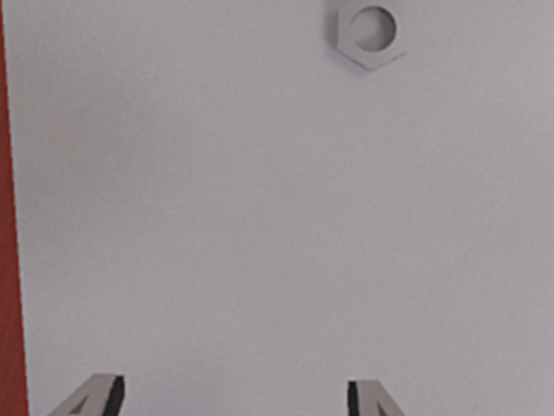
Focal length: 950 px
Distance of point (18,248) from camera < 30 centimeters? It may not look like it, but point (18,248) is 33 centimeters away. No.
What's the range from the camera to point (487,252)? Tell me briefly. 32 centimeters.
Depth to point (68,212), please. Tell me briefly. The camera is 32.8 centimeters from point (68,212).
